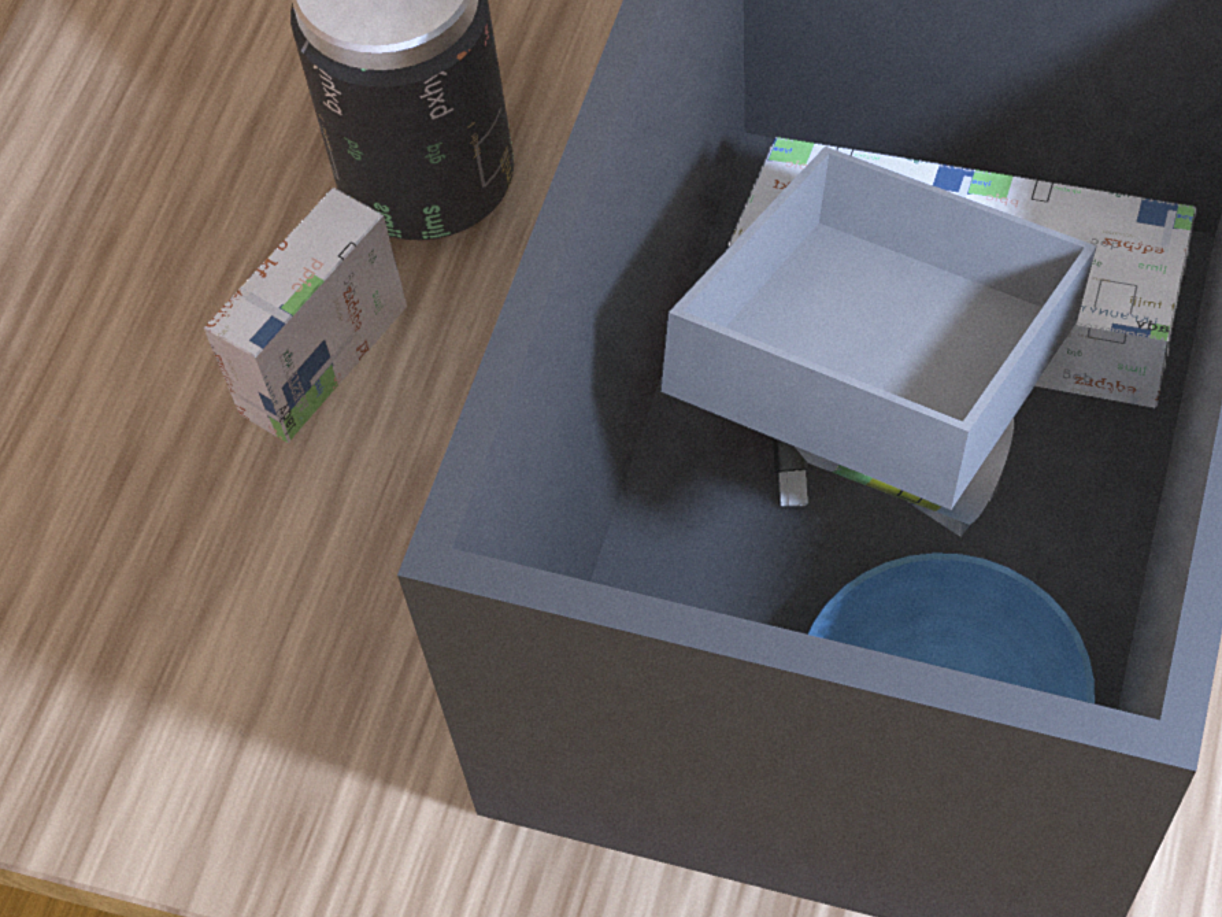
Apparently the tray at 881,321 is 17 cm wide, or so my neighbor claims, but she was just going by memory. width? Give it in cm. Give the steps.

Depth ≈ 81.5 cm
Opposite edges: (722, 255), (1034, 382)
Apparent size = √((1034 − 722)² + (382 − 255)²) = 337 px
Focal length ≈ 2150 px
Actual size = depth × apparent size / focal length = 81.5 × 337 / 2150 = 12.8 cm
